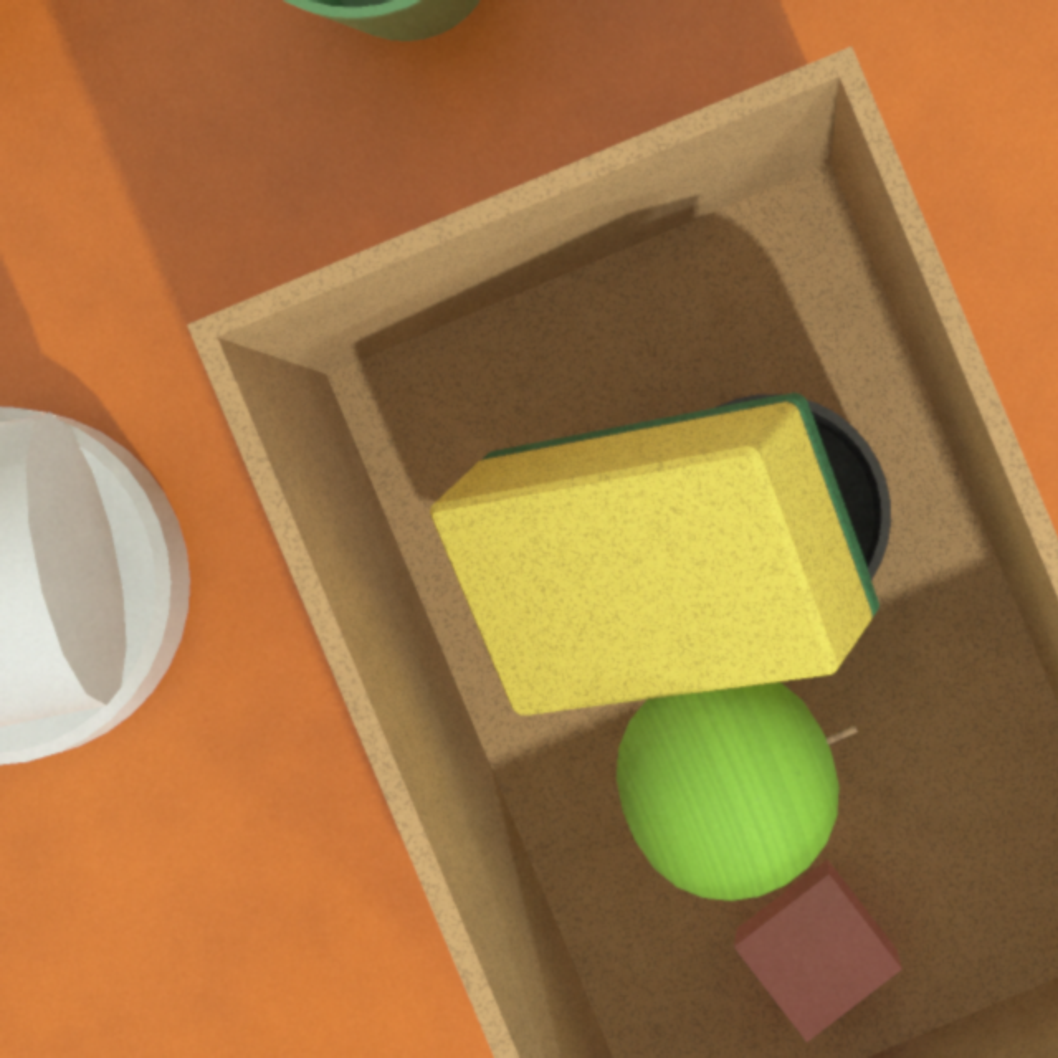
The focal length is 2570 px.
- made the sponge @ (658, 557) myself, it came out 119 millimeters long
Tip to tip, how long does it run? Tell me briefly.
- 119 millimeters, going by the figure you gave.
